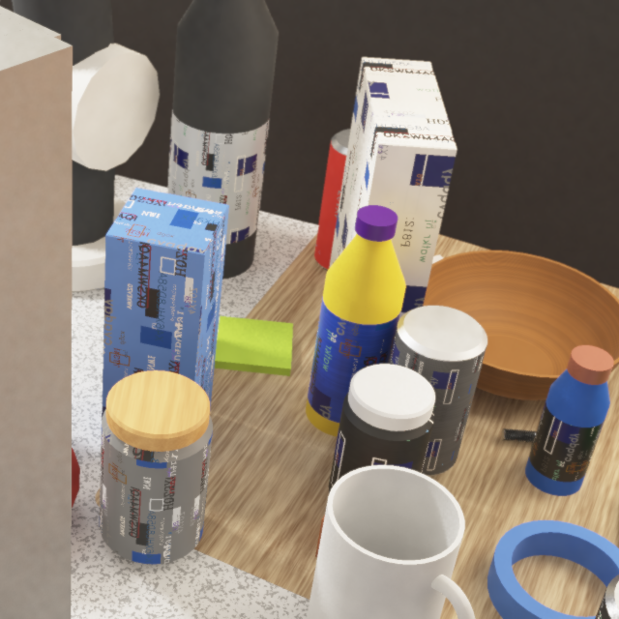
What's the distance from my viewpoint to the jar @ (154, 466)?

770 millimeters

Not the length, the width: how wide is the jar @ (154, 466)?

72 millimeters

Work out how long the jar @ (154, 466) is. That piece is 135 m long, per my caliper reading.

It looks closer to 135 millimeters, so I'd double-check that 135 m.

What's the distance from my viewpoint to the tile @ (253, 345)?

1030 millimeters

